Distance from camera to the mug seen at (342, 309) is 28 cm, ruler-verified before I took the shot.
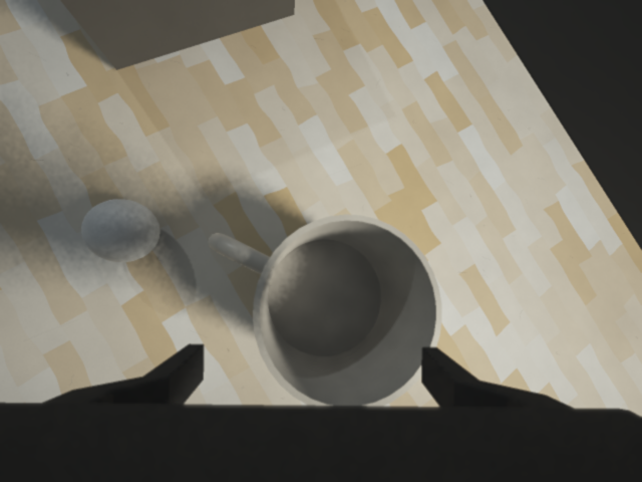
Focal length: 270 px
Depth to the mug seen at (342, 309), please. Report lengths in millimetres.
280

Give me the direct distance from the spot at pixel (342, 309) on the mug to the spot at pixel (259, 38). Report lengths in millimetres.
319

